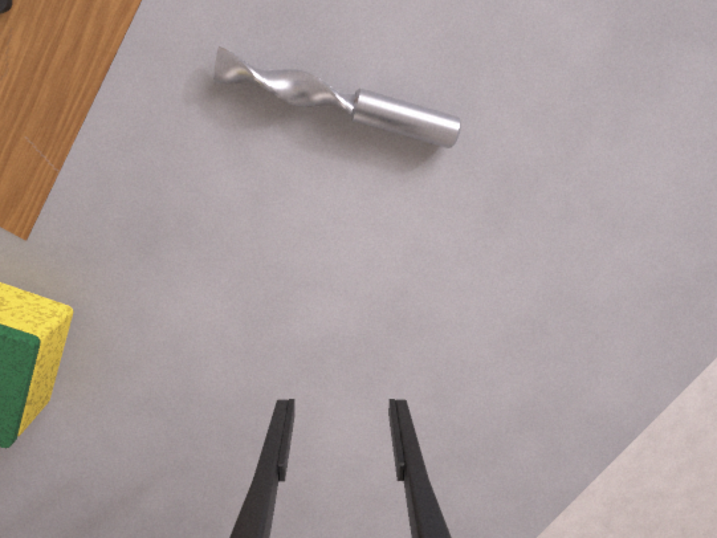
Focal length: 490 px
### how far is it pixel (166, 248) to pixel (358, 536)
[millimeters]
194 mm.

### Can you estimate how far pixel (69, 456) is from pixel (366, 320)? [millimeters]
167 mm.

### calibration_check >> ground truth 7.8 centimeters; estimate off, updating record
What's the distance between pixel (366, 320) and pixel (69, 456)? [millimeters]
78 mm.

